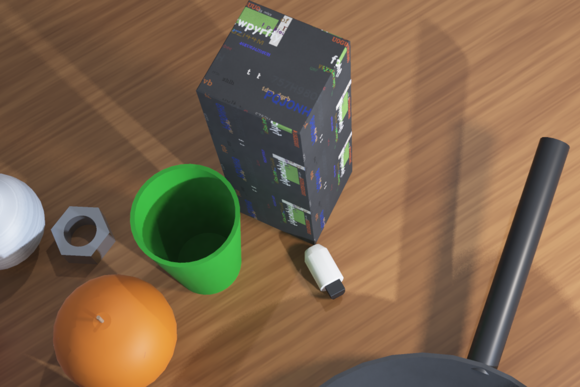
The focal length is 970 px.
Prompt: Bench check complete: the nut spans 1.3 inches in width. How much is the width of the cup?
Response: 2.3 inches

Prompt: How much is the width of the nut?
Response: 1.3 inches wide.

